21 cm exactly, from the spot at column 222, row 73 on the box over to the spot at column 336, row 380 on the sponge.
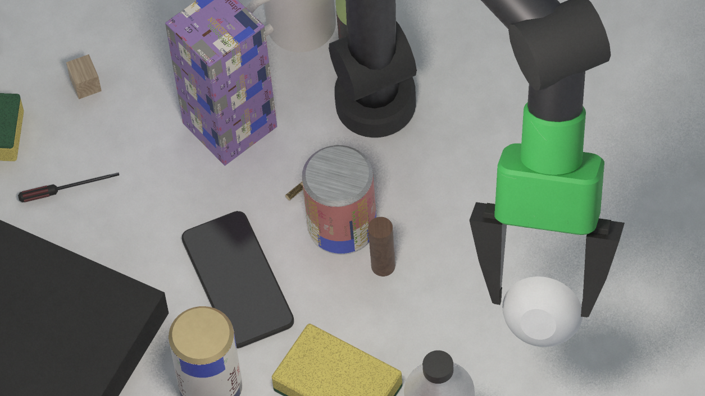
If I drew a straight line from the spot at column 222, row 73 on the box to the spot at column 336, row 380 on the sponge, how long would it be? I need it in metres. From the spot at column 222, row 73 on the box to the spot at column 336, row 380 on the sponge it is 0.21 metres.
